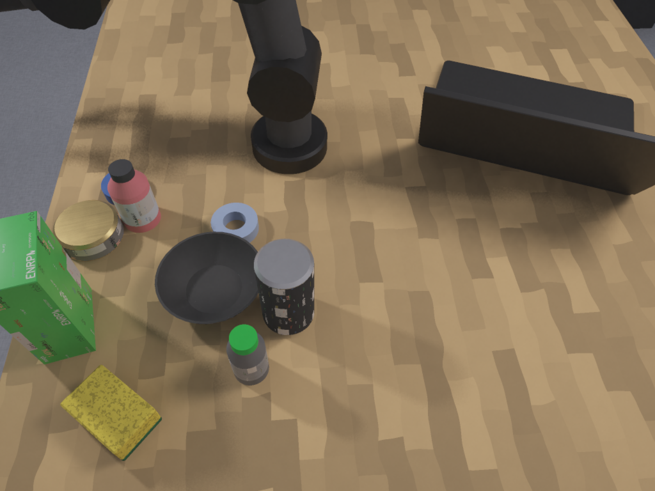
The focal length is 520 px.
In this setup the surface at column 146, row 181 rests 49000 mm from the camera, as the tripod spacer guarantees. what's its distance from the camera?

It looks closer to 694 mm, so I'd double-check that 49000 mm.

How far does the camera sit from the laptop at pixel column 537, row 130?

About 656 mm.

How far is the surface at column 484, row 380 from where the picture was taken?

Depth: 624 mm.

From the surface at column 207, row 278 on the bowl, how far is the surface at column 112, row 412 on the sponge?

Close to 203 mm.

